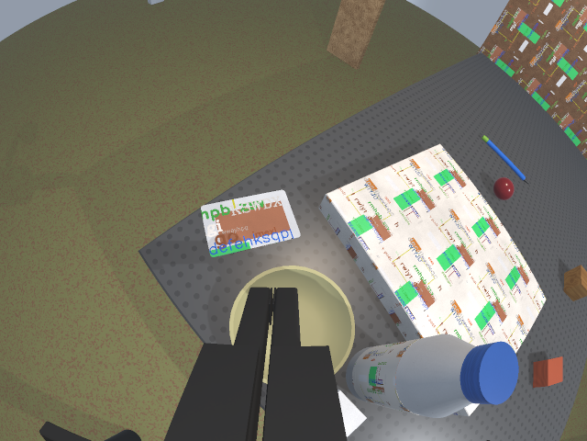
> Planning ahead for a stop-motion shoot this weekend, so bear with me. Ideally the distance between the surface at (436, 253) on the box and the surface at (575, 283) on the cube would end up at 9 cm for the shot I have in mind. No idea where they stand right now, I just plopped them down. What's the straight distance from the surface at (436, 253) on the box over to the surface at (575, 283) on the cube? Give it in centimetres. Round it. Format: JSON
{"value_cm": 31}
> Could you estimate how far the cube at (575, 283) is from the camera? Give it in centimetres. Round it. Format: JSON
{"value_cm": 28}
